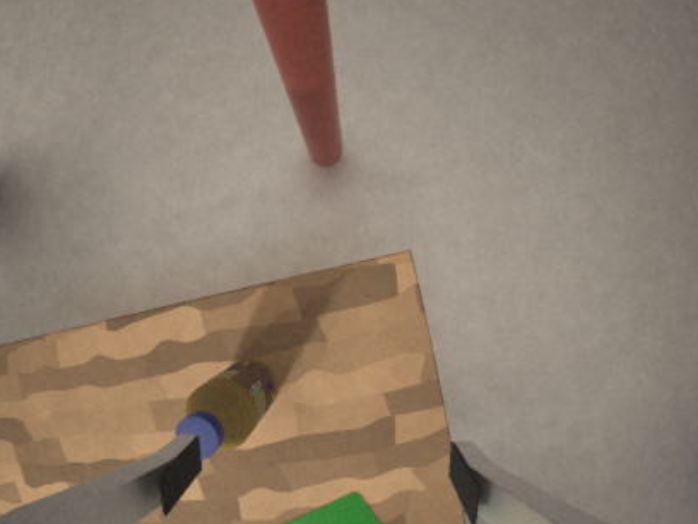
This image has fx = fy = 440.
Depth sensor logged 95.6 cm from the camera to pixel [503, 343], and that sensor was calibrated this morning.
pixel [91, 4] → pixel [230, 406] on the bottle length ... 137.1 cm.
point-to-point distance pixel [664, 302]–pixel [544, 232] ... 41.2 cm.
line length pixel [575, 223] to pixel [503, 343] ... 34.1 cm.
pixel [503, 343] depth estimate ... 95.6 cm.
